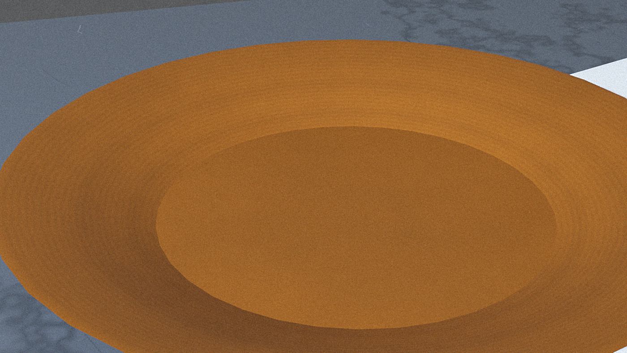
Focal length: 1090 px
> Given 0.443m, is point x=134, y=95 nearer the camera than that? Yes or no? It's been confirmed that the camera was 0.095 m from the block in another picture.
yes
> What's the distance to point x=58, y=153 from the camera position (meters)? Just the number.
0.331
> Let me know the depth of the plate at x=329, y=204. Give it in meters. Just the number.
0.326
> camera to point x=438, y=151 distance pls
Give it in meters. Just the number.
0.358
